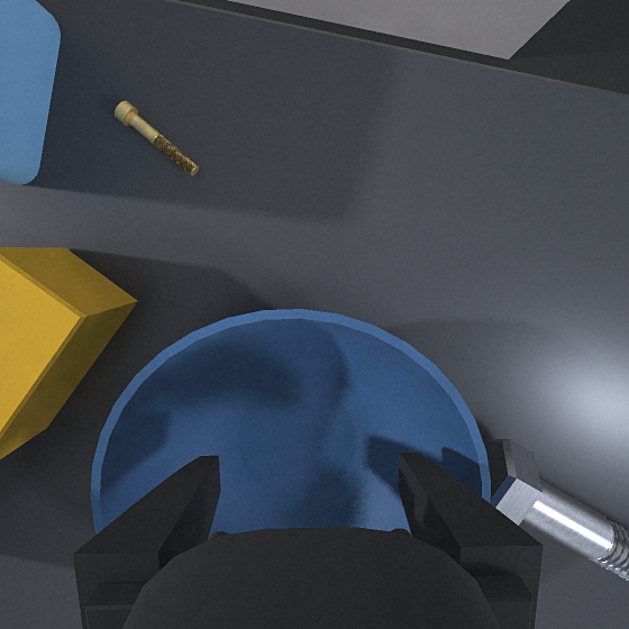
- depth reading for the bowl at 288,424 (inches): 7
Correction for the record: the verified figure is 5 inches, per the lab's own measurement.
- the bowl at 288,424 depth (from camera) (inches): 5
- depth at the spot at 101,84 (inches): 4
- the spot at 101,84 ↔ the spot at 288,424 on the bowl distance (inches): 5
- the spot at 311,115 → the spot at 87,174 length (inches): 3
